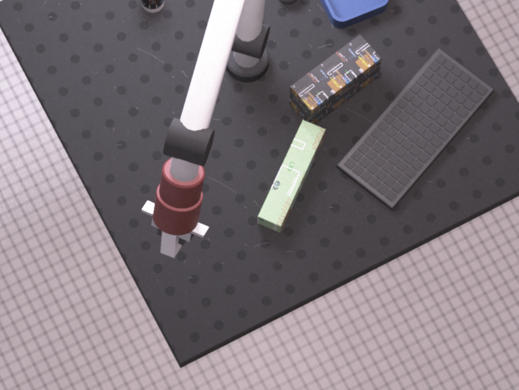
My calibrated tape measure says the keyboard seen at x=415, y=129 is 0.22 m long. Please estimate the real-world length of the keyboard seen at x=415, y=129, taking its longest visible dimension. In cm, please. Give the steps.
Physical span ≈ 22.0 cm, as given
Answer: 22.0 cm
